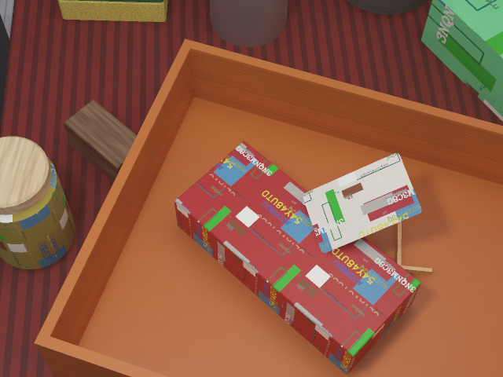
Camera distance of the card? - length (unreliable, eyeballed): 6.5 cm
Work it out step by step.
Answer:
Actual span ≈ 8.5 cm
Edge pixels: (312, 223), (410, 182)
Apparent span = √((410 - 312)² + (223 - 182)²) = 106 px
Focal length ≈ 830 px
Distance from the camera = focal length · actual span / apparent span = 830 · 8.5 / 106 = 66.6 cm
